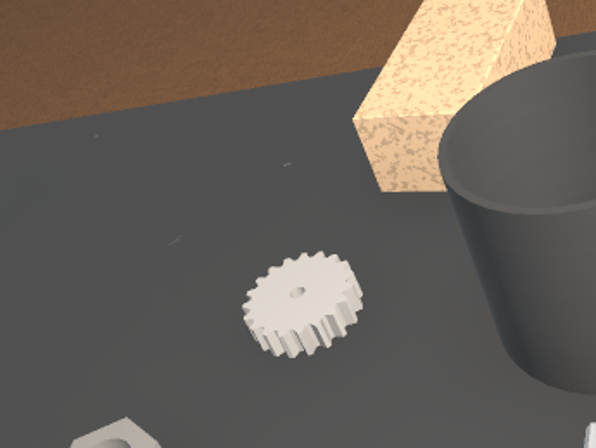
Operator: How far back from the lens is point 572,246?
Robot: 12.2 inches
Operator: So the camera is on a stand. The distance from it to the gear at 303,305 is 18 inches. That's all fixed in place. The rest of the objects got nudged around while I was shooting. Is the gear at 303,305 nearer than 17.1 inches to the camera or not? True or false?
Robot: False
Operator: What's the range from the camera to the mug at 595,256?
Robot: 13.2 inches
